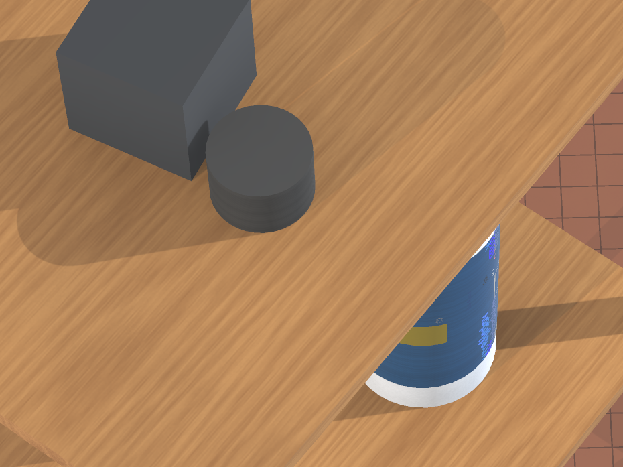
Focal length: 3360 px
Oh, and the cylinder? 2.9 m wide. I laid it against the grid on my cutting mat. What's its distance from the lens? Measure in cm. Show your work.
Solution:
2.9 m can't be right, so I'll go by the picture.
Real size ≈ 2.9 cm
Opposite edges: (208, 172), (313, 166)
Size in the image = √((313 − 208)² + (172 − 166)²) = 105 px
Depth = focal length × real size / size in the image = 3360 × 2.9 / 105 = 92.8 cm
